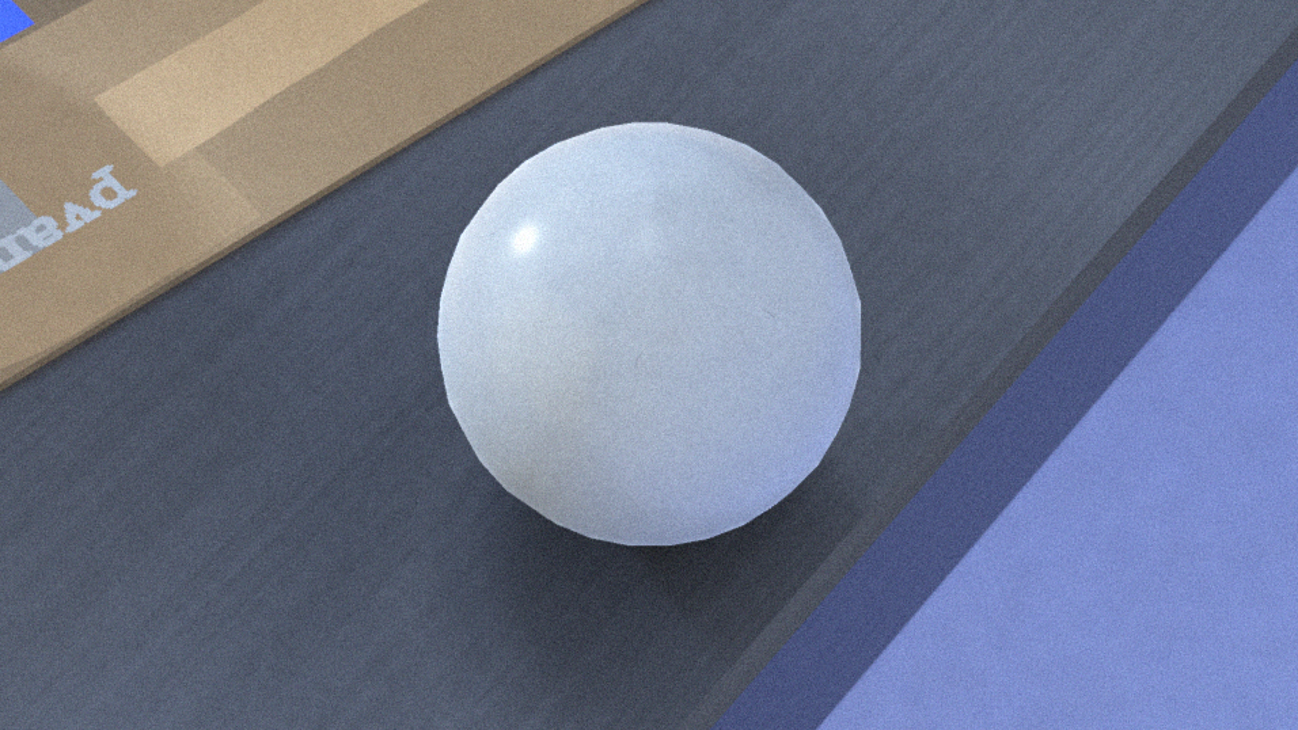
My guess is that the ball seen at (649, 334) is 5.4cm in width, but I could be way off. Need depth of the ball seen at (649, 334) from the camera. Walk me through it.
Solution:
Physical size ≈ 4.2 cm
Edge pixels: (437, 333), (860, 333)
Size in pixels = 860 - 437 = 423 px
Focal length ≈ 3420 px
Distance from the camera = focal length × physical size / size in pixels = 3420 × 4.2 / 423 = 34.0 cm
